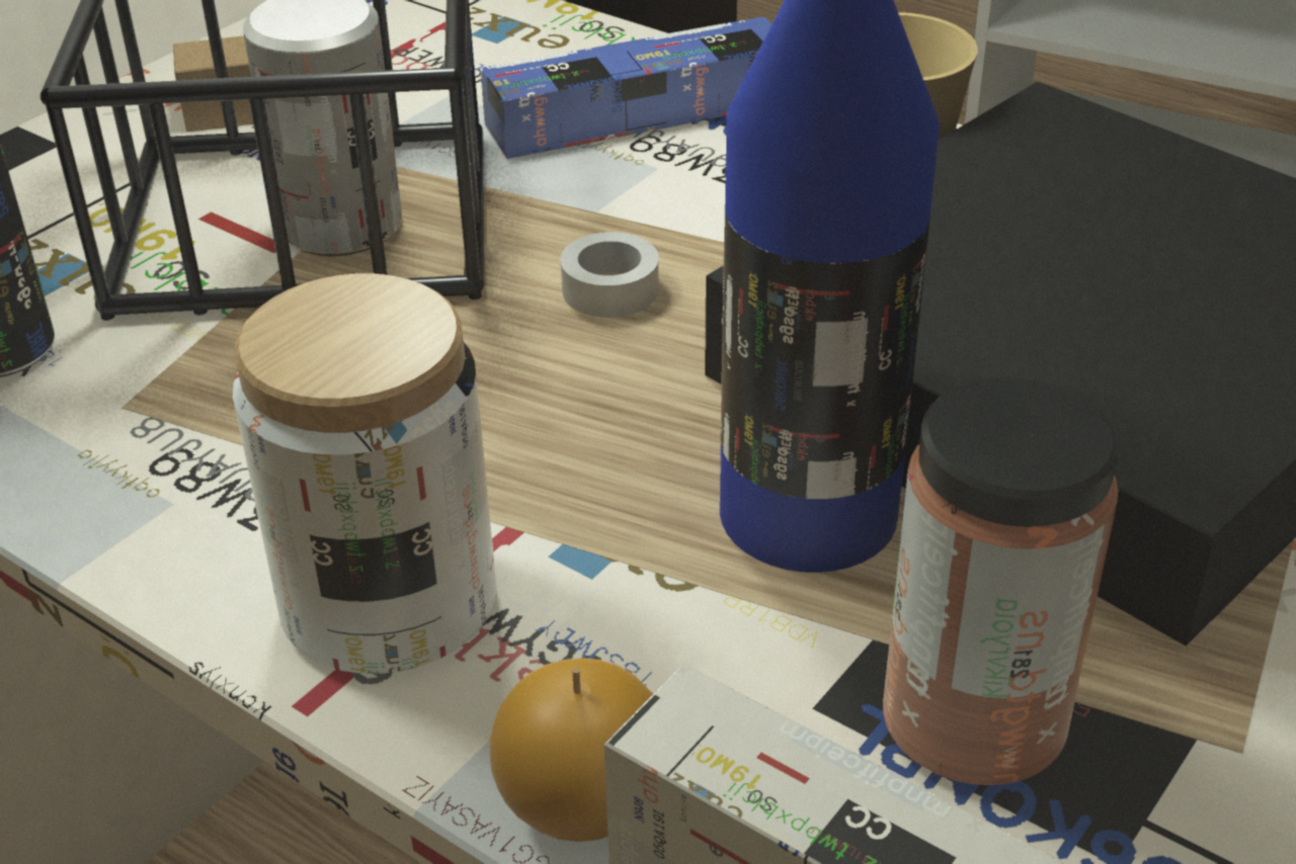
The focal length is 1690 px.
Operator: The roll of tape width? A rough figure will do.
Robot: Around 5 centimeters
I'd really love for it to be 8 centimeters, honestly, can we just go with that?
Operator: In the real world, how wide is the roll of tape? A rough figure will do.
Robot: Around 5 centimeters
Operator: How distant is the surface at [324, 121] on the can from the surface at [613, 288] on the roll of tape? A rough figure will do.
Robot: Around 16 centimeters
